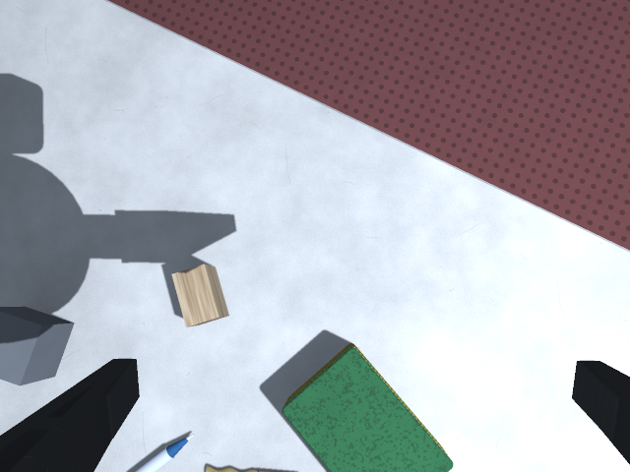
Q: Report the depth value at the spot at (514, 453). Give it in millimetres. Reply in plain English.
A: That's 338 mm.
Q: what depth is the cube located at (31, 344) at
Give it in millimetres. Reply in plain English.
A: I'd say 324 mm.
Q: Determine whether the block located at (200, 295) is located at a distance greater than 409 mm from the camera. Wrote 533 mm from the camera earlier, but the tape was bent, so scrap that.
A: nope
